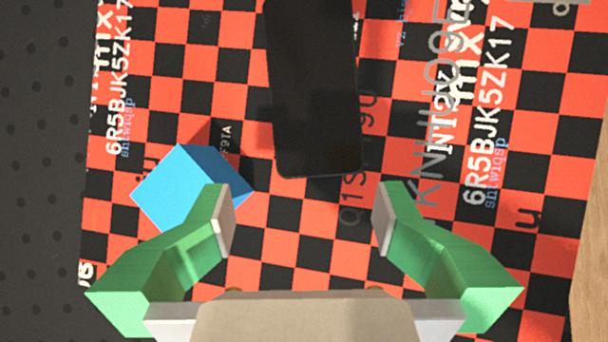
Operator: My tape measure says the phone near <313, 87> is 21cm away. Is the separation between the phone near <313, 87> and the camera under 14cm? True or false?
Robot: false
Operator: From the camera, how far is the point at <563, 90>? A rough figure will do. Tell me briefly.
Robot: 19cm from the camera.
